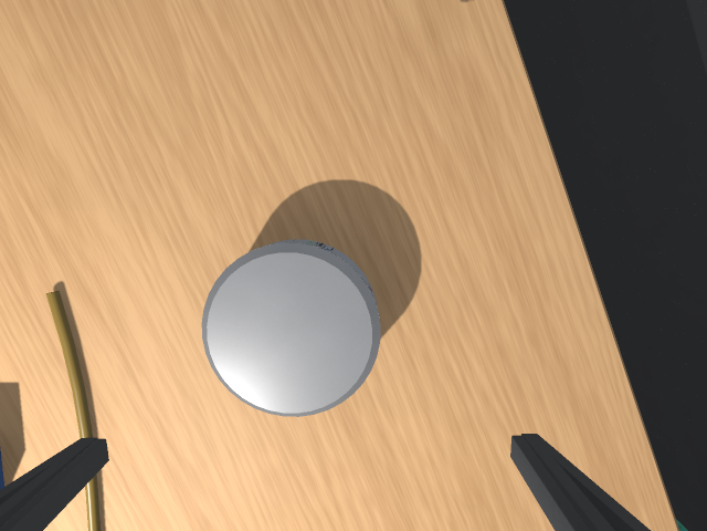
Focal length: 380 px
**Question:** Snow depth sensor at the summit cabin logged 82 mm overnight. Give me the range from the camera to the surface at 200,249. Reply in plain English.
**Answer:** Roughly 208 mm from the viewpoint.

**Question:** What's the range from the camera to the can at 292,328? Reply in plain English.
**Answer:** Somewhere near 176 mm.

